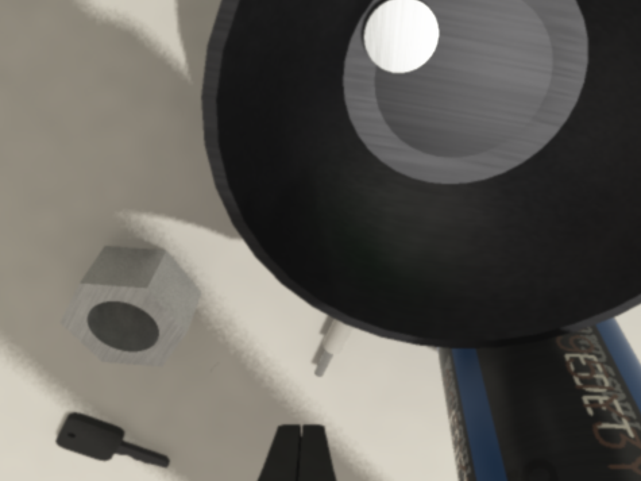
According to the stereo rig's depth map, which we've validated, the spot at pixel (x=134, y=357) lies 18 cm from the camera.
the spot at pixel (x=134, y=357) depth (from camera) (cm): 18
